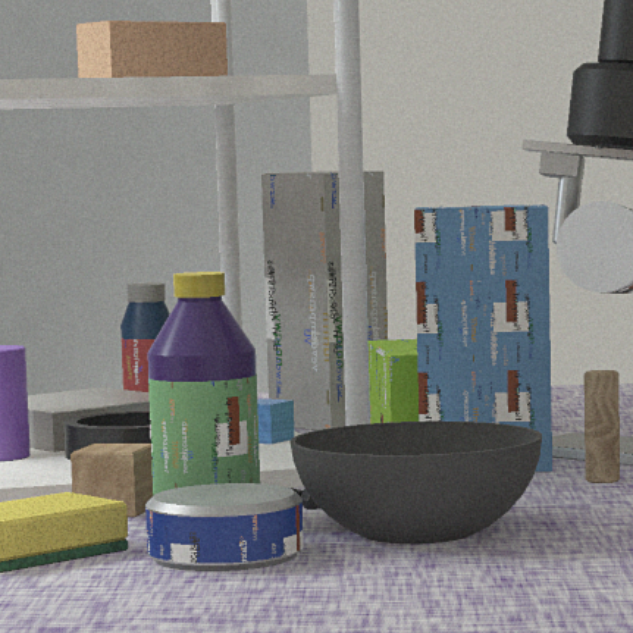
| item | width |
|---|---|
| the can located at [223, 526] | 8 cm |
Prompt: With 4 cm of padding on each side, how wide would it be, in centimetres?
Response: 16 cm

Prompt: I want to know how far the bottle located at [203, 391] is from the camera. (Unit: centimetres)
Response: 123 cm

